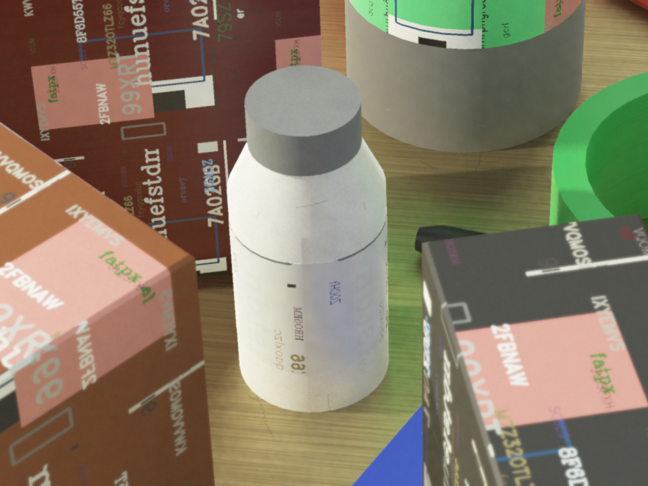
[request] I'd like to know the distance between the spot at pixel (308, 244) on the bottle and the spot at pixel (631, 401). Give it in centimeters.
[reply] 23.3 cm
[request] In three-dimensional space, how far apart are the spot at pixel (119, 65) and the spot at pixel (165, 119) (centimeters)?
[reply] 2.3 cm
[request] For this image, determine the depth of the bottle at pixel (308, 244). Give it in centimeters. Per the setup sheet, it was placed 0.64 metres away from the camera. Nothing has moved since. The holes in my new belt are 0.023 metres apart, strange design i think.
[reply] 64 cm
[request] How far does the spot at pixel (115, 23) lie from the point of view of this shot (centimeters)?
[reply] 66.3 cm
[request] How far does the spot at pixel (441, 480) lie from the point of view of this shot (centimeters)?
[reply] 45.1 cm
